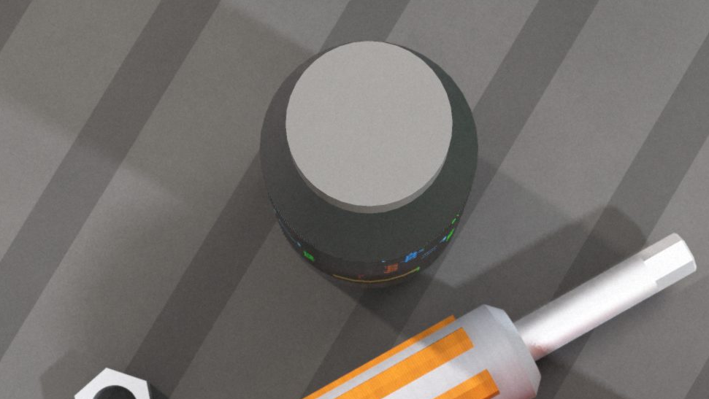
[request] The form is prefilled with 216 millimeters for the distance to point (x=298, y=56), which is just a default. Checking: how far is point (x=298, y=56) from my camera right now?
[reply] I'd estimate 592 millimeters.
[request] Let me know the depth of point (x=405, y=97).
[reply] Maybe 472 millimeters.
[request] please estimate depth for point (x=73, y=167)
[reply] Close to 590 millimeters.
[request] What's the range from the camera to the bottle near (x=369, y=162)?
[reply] Depth: 471 millimeters.
